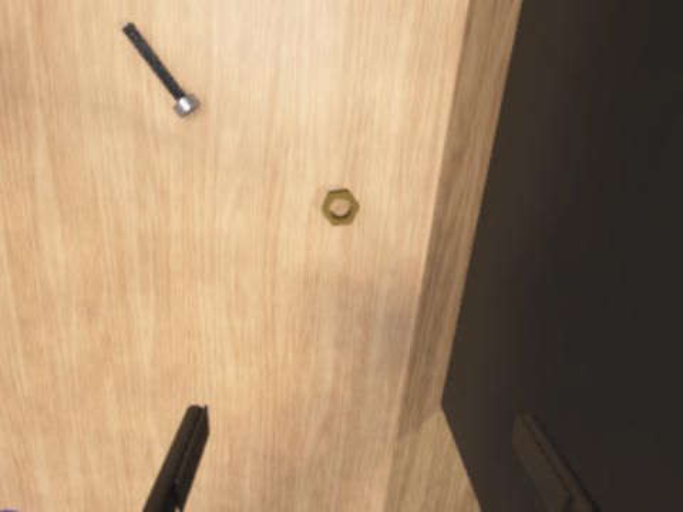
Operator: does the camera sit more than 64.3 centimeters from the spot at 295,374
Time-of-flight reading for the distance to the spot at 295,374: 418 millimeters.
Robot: No.
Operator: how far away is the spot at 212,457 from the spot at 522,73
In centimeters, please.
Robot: 88.1 centimeters.
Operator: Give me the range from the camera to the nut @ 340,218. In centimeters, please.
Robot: 36 centimeters.
